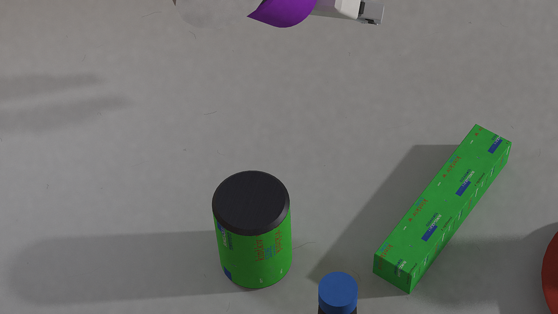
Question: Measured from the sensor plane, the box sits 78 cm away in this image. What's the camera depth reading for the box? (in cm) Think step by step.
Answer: Distance from the camera = 78.0 cm (given)
So the depth is 78.0 cm.
